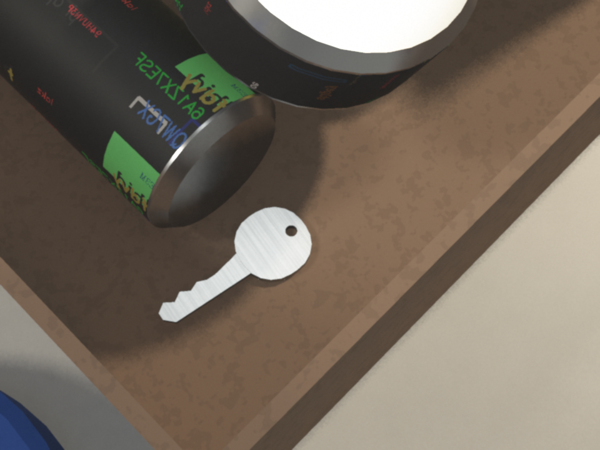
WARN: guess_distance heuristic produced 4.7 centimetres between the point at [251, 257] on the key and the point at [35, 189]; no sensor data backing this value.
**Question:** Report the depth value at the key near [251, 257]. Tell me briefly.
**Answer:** Its depth is about 30.4 centimetres.

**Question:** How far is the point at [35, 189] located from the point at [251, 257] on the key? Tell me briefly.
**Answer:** About 7.7 centimetres apart.

